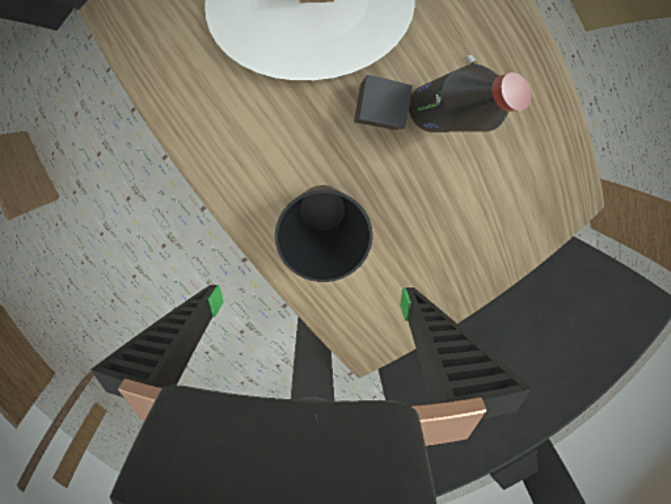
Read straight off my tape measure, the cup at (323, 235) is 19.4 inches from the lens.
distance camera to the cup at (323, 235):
19.4 inches.
